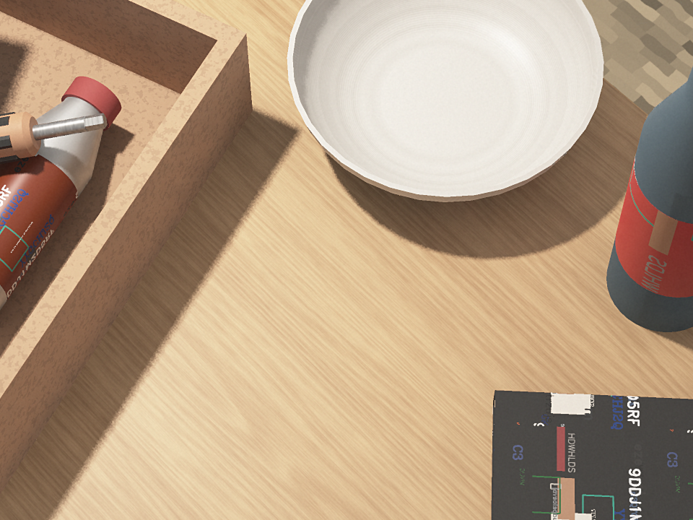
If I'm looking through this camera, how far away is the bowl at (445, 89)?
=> 109 centimeters
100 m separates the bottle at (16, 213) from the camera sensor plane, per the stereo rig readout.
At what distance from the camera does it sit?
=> That 100 m doesn't fit this picture. I'd estimate 100.4 centimeters.
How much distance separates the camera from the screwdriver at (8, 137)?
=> 99.8 centimeters
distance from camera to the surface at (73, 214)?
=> 105.4 centimeters
